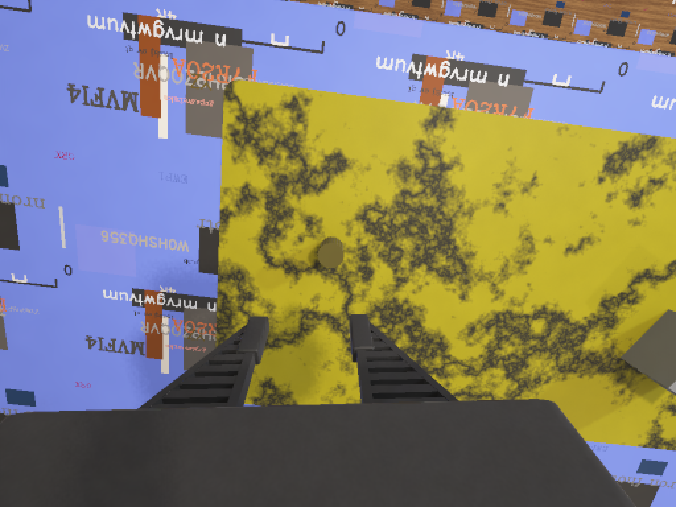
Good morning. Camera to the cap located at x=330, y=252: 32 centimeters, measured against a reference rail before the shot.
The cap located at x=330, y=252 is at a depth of 32 centimeters.
